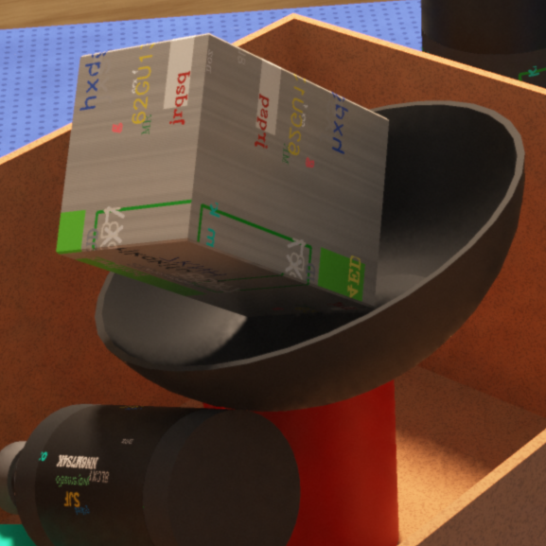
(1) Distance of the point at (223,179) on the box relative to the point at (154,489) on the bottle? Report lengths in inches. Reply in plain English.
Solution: As the crow flies, the point at (154,489) on the bottle to the point at (223,179) on the box is 4.5 inches.
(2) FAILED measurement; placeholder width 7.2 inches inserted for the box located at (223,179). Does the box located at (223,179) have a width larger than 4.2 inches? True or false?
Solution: True
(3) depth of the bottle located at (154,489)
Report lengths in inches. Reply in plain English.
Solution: The depth of the bottle located at (154,489) is 30.7 inches.
